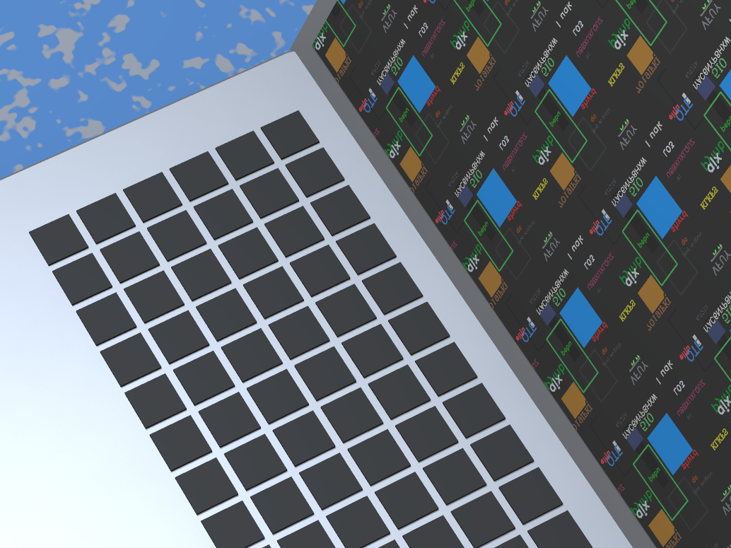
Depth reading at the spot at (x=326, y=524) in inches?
37.1
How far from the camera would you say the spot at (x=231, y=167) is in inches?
40.1
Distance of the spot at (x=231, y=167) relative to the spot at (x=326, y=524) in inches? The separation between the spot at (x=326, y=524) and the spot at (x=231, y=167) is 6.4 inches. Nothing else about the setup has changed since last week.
6.4
